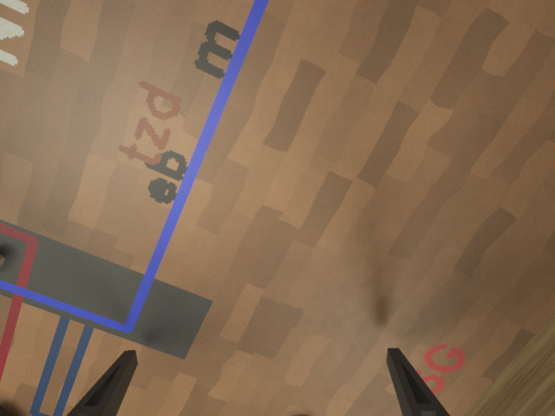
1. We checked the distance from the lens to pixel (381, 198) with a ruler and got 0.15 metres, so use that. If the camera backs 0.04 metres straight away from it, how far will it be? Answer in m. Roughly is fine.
0.19
